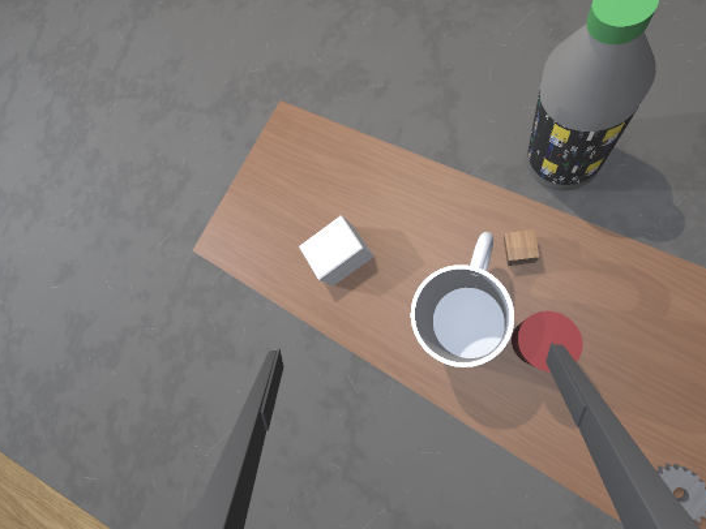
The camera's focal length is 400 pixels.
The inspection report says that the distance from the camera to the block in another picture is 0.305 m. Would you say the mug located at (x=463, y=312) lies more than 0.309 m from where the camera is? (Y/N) Y
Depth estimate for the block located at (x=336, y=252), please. 0.376 m
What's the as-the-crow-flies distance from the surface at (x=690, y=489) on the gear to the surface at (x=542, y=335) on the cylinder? 0.166 m
